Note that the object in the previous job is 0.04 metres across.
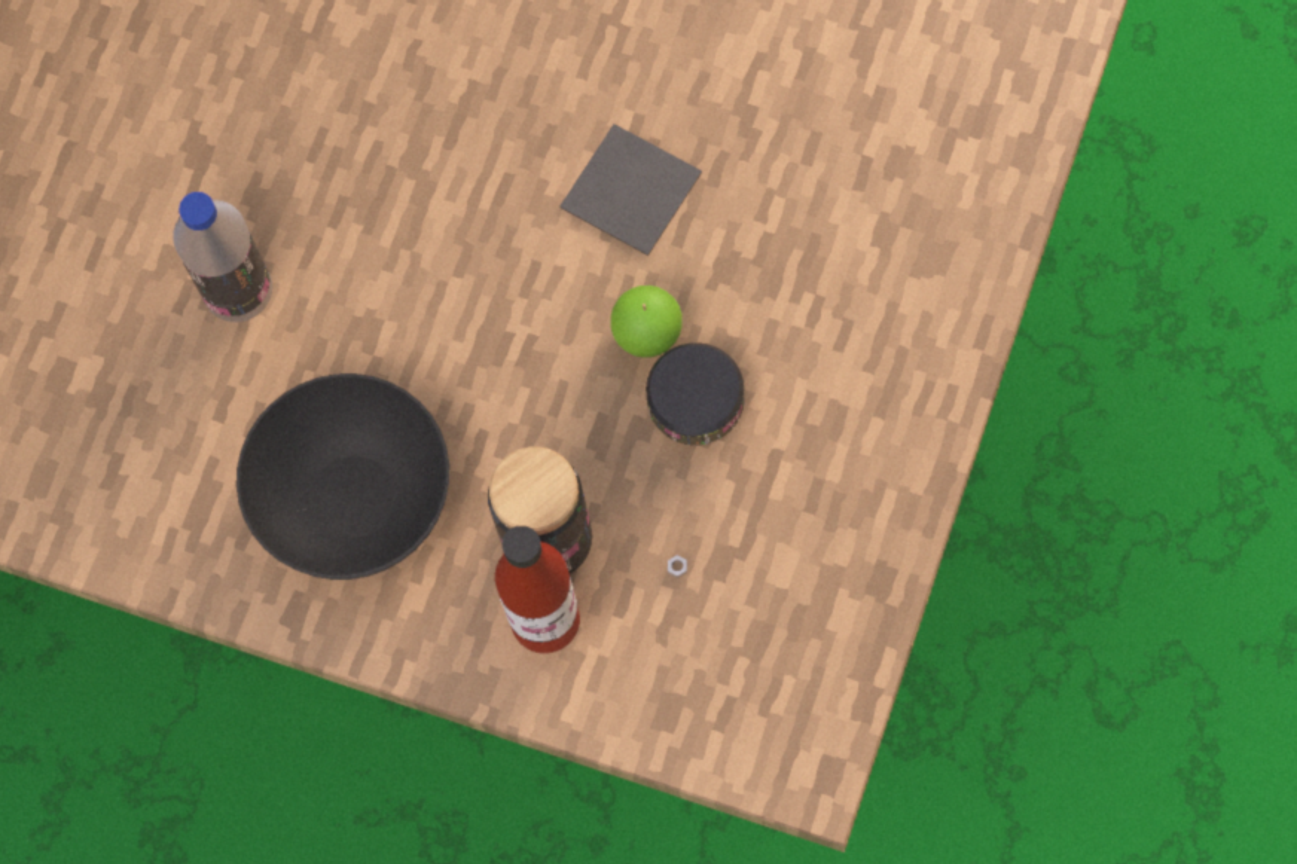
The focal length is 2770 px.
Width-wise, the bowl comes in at 0.18 metres.
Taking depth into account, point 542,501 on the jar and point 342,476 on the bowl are 0.25 metres apart.
